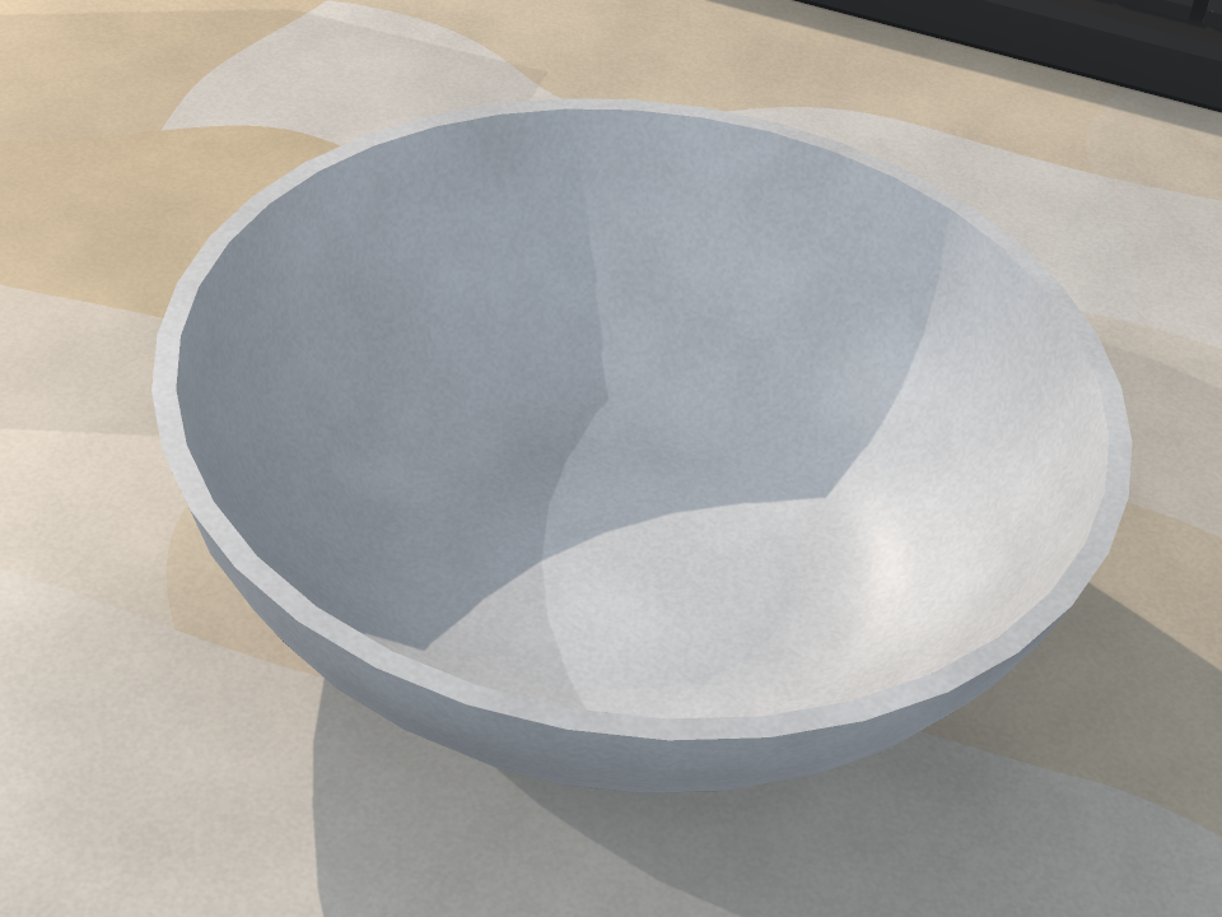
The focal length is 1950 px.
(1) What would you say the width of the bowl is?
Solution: 122 millimetres
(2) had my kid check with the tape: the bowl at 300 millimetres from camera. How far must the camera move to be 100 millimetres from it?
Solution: 200 millimetres
